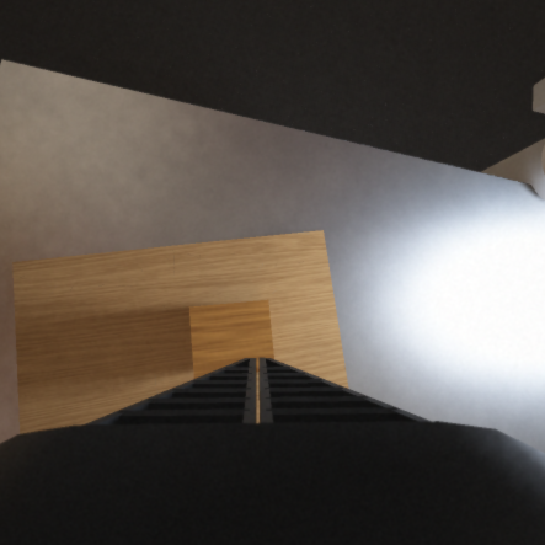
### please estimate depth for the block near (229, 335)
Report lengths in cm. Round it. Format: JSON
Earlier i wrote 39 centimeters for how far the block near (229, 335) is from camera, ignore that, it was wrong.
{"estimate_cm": 30}

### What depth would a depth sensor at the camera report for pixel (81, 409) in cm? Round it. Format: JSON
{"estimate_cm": 33}

